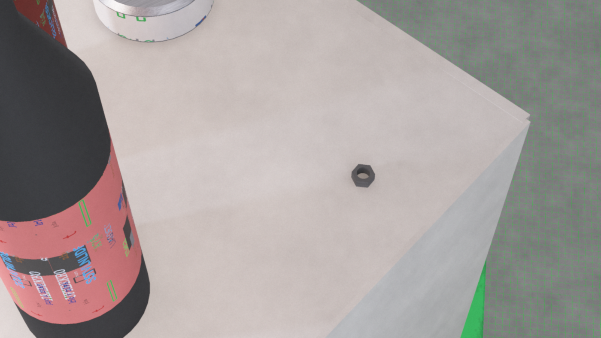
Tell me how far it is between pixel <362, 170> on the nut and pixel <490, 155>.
approximately 0.083m
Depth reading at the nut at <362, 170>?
approximately 0.648m
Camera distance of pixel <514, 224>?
approximately 2.128m
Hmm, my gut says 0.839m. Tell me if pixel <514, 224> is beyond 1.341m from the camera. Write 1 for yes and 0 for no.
1
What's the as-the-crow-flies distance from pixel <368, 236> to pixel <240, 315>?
approximately 0.092m
